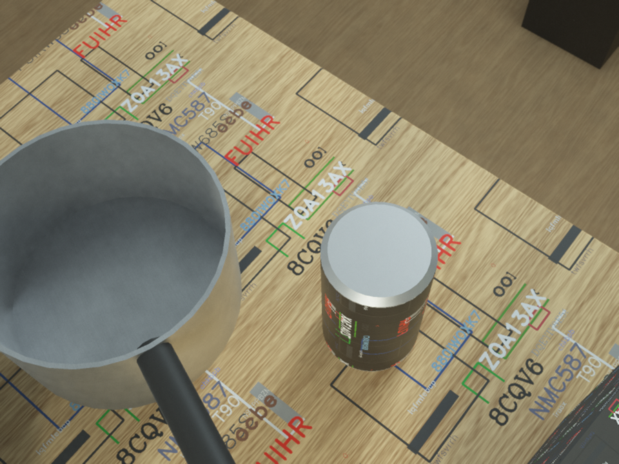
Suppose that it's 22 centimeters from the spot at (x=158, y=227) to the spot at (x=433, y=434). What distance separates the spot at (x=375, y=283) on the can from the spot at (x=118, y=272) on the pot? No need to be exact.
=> 20 centimeters
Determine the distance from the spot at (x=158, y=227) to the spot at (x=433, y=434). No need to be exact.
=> 22 centimeters
